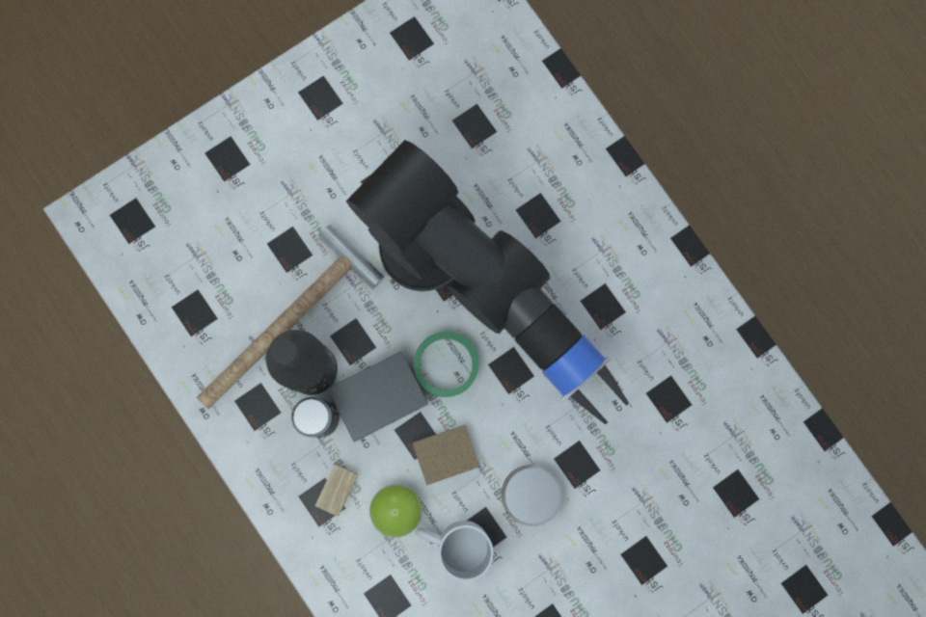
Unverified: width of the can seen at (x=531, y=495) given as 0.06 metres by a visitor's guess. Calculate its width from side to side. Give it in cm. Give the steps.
Distance from the camera ≈ 151.6 cm
Endpoints: (510, 473), (553, 516)
Size in pixels = sqrt((553 - 510)^2 + (516 - 473)^2) = 61 px
Focal length ≈ 1080 px
Real size = distance from the camera * size in pixels / focal length = 151.6 * 61 / 1080 = 8.6 cm
